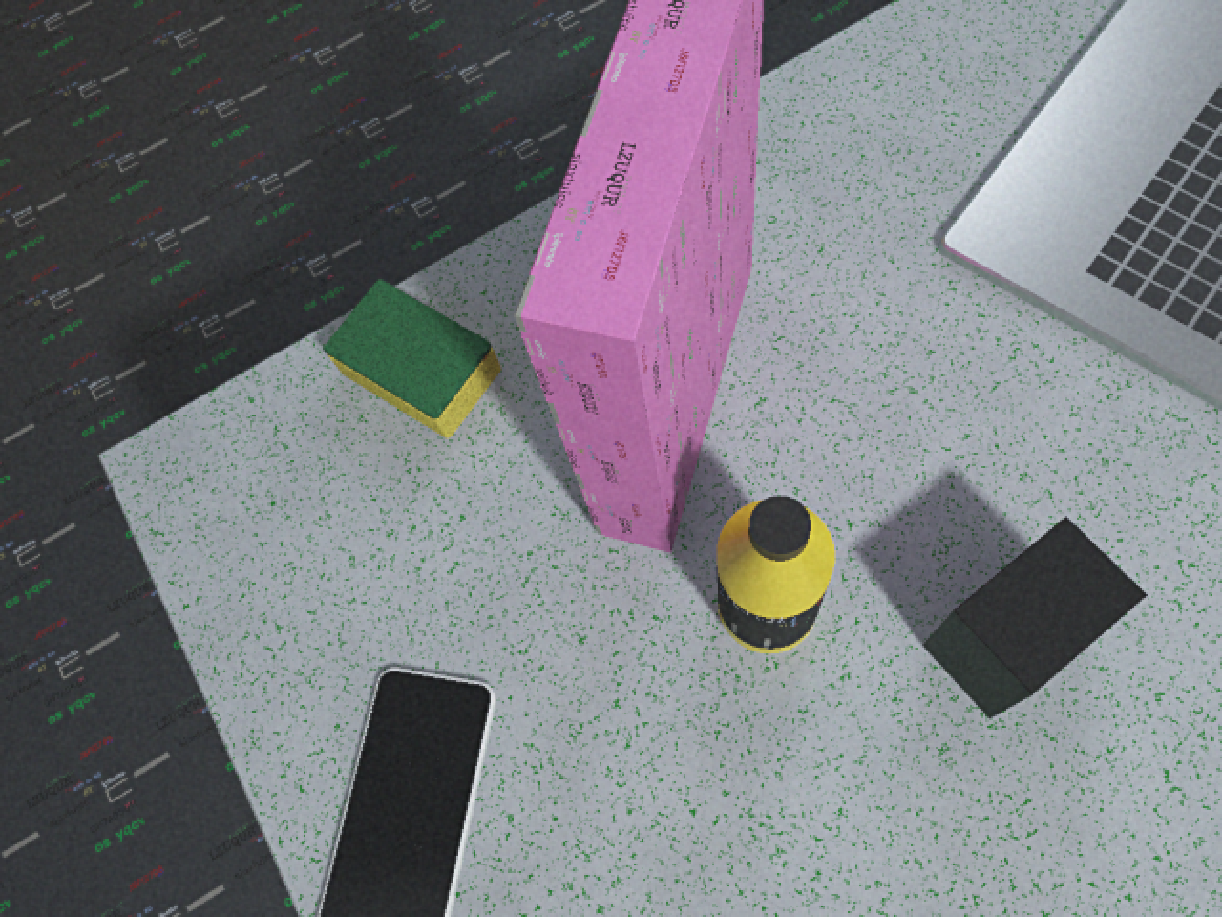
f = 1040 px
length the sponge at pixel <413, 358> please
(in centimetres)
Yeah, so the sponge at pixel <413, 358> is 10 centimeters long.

10 centimeters

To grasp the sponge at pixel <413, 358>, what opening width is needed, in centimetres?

6.5 centimeters

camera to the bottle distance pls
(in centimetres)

48.5 centimeters

